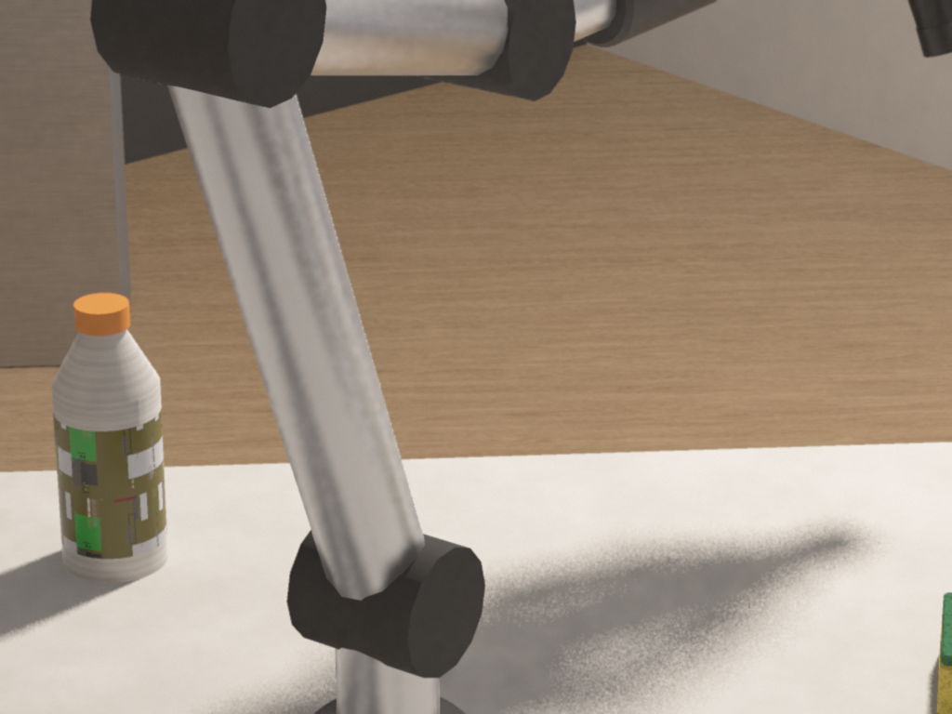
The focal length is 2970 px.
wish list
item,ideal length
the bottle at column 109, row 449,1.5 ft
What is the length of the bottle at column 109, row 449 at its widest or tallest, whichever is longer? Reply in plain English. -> That's around 0.5 ft.
